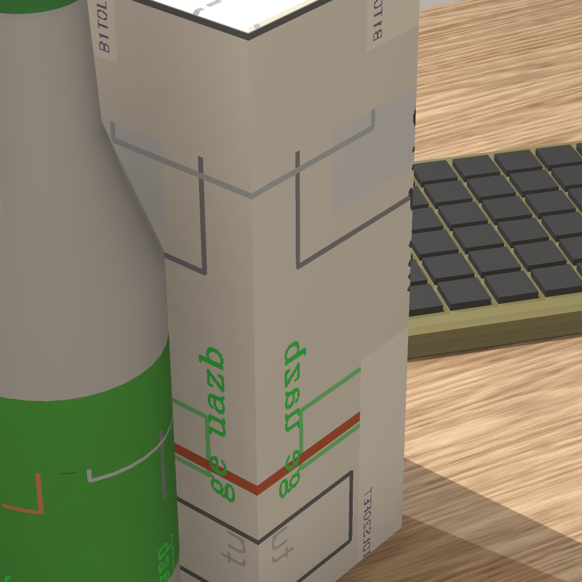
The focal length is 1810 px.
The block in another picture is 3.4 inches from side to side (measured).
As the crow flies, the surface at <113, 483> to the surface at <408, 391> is 8.1 inches.
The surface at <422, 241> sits 28.4 inches from the camera.
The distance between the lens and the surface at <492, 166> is 30.5 inches.
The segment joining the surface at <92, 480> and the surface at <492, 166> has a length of 13.6 inches.
